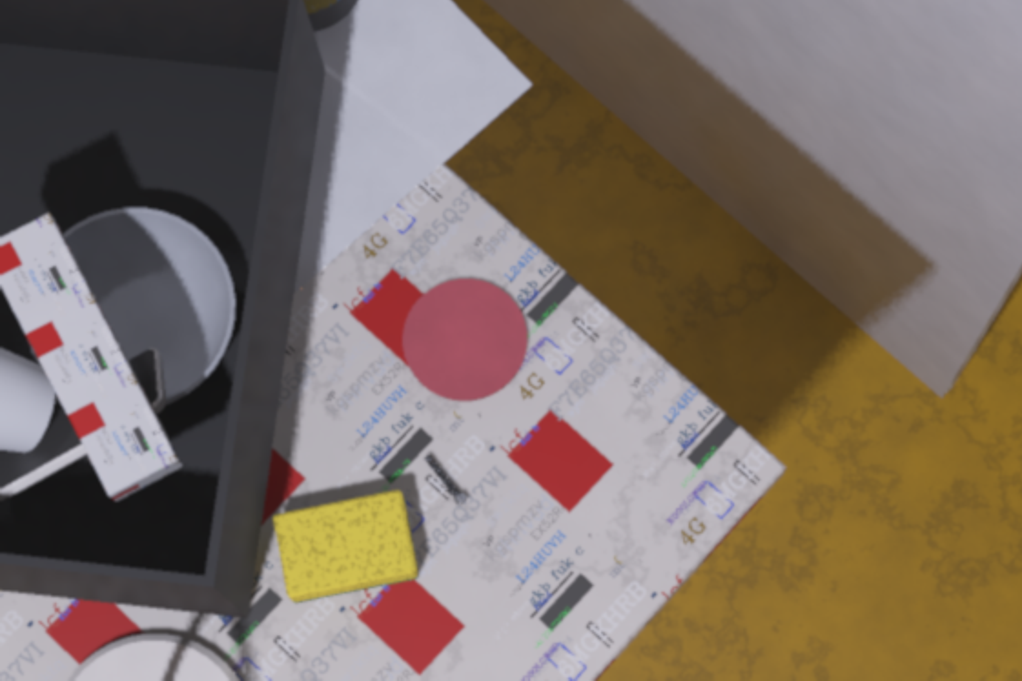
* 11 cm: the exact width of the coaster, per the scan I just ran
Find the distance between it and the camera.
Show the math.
Real span ≈ 11.0 cm (as stated)
Opposite edges: (403, 339), (527, 339)
Span in pixels = 527 − 403 = 124 px
Focal length ≈ 2750 px
Distance from the camera = focal length × real span ÷ span in pixels = 2750 × 11.0 ÷ 124 = 244.0 cm
